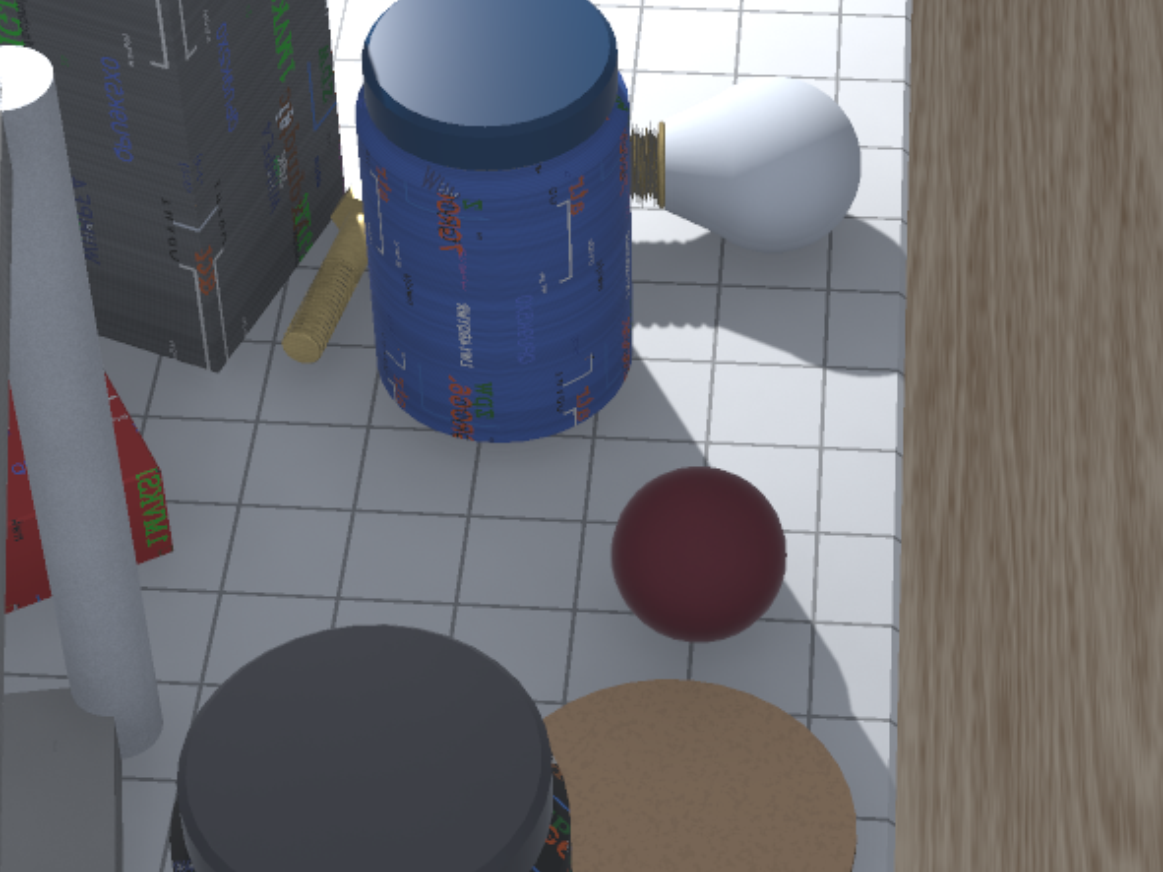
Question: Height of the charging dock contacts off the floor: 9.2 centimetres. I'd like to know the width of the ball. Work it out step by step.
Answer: Depth ≈ 84.2 cm
Endpoints: (612, 554), (786, 554)
Size in the image = 786 - 612 = 174 px
Focal length ≈ 3350 px
Physical size = depth * size in the image / focal length = 84.2 * 174 / 3350 = 4.4 cm
